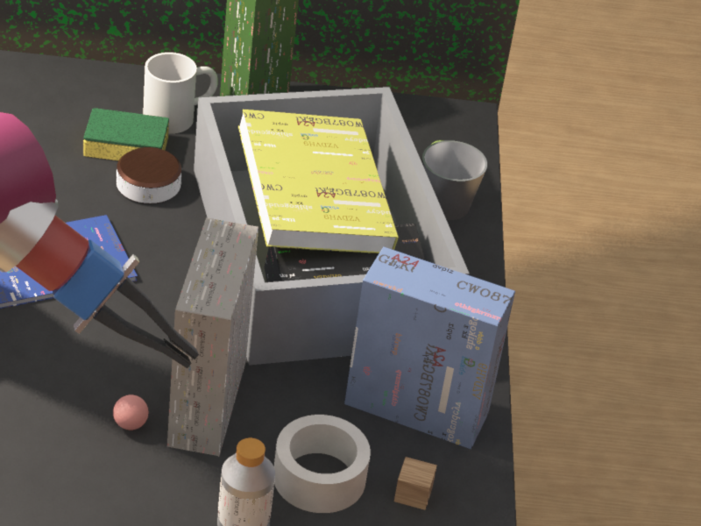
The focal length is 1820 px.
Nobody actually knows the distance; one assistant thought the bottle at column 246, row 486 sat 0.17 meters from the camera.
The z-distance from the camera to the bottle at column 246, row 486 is 1.93 meters.
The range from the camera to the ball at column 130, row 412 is 2.07 meters.
